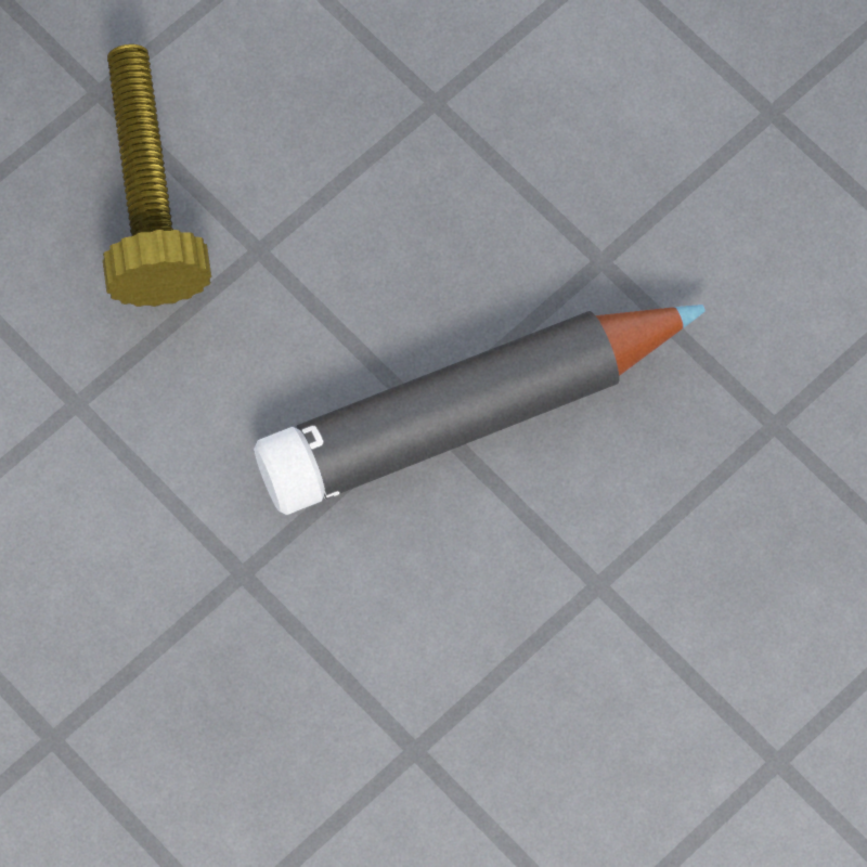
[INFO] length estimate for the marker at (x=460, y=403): 87 mm
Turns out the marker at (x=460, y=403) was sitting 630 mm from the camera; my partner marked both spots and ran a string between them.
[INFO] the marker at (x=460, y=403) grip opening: 14 mm
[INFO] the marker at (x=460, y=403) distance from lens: 630 mm
